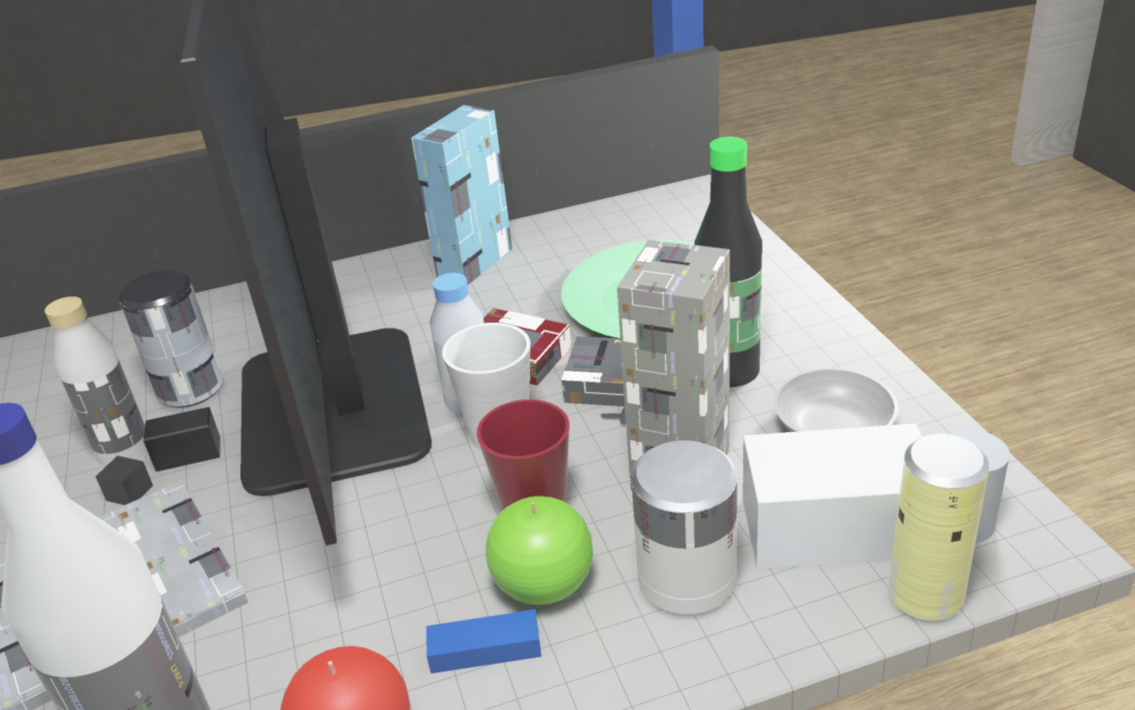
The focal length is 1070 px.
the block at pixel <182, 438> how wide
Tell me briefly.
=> I'd estimate 0.063 m.
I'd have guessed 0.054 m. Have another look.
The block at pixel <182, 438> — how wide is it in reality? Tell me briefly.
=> That'd be about 0.063 m.
